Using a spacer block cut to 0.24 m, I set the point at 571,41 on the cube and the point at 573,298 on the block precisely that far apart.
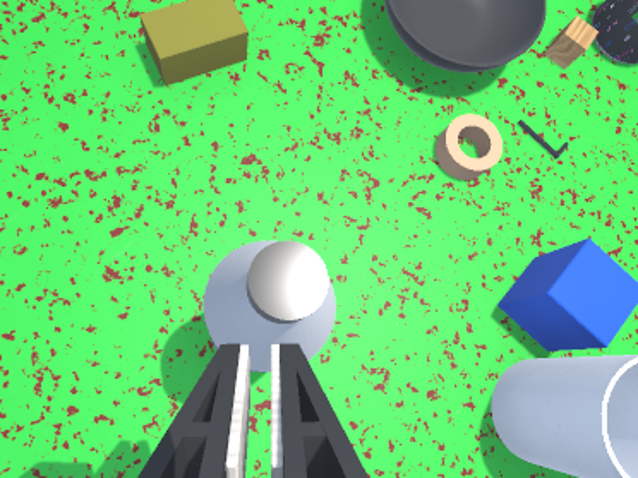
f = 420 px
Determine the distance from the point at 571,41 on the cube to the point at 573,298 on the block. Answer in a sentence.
From the point at 571,41 on the cube to the point at 573,298 on the block it is 0.24 m.
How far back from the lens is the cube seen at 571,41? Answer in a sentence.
The depth at the cube seen at 571,41 is 0.417 m.
